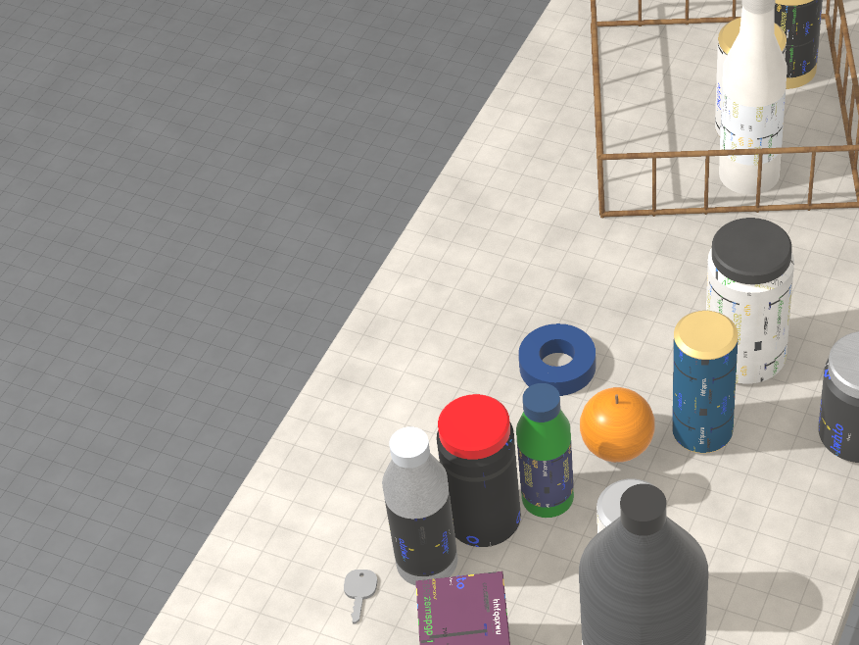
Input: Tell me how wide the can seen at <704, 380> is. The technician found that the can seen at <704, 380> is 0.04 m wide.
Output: 0.04 m
